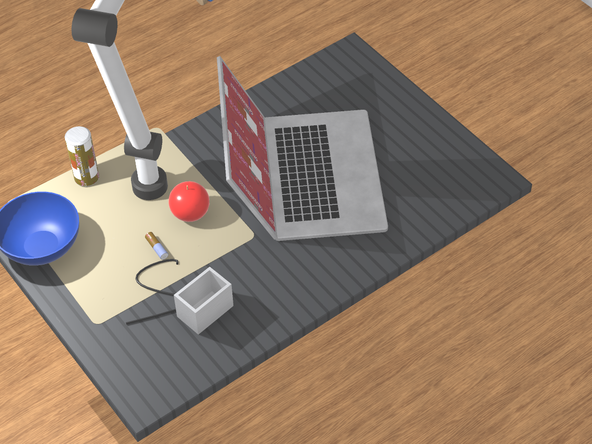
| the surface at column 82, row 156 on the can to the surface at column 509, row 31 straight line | 1.8m. |
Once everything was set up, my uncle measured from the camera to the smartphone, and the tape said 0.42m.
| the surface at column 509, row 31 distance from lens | 3.9m. |
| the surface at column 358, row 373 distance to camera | 3.1m. |
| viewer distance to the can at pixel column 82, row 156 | 2.6m. |
